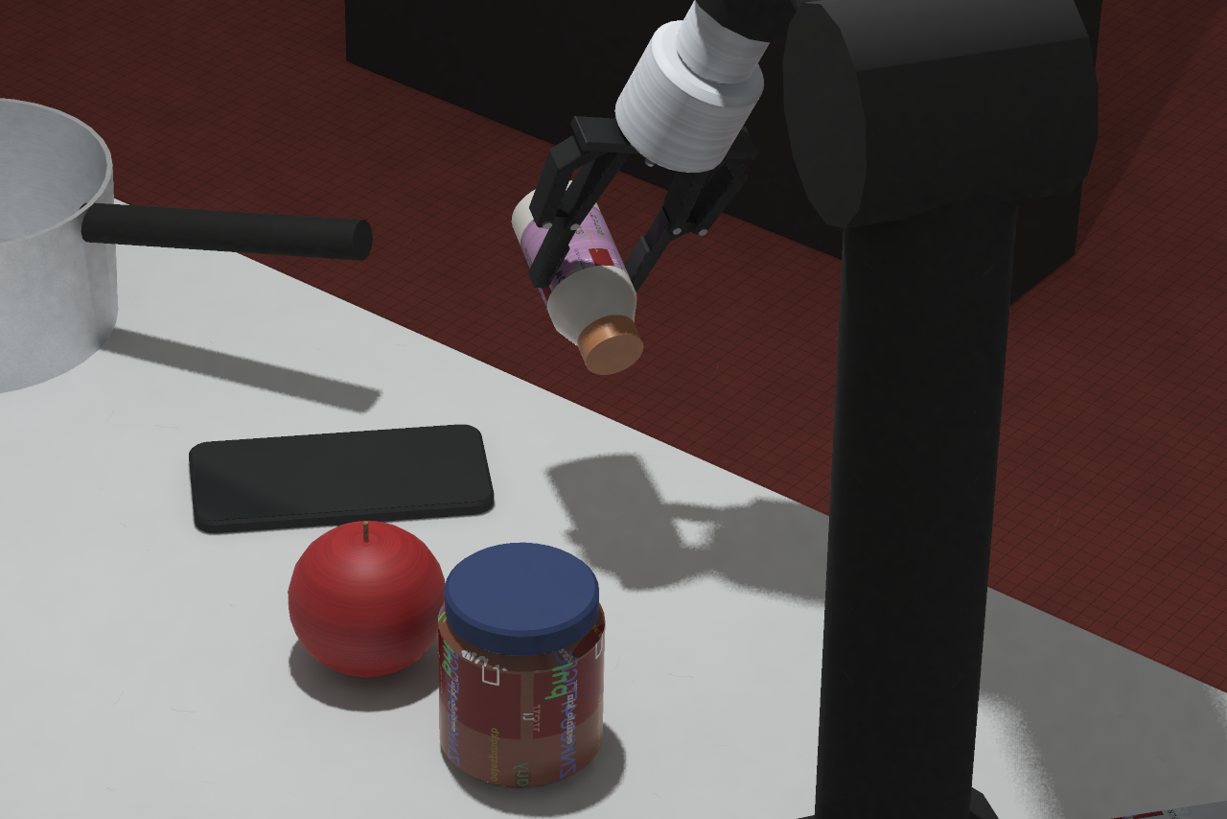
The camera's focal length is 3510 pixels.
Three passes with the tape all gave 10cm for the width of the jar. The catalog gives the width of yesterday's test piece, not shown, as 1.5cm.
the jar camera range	211cm
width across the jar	10cm
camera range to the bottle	225cm
